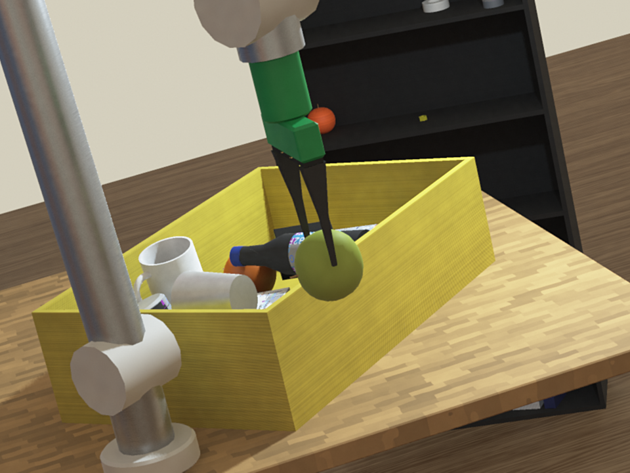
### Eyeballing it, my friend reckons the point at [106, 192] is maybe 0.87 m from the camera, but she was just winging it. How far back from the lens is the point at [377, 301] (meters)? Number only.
2.87

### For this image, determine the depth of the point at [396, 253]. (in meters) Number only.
2.92

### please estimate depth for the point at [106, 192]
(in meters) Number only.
7.51

